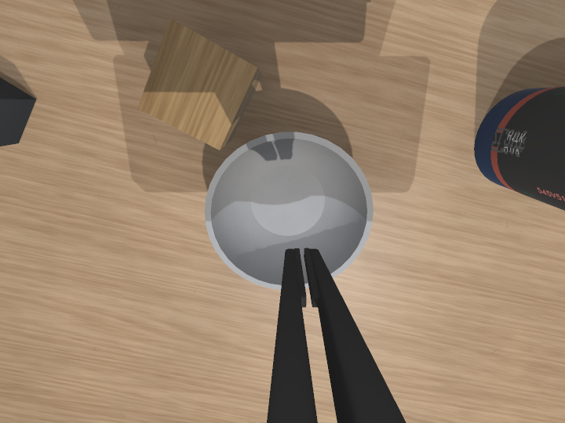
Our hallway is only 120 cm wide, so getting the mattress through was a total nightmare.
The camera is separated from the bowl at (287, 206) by 18 cm.
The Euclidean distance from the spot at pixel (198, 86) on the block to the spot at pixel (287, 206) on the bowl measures 8 cm.
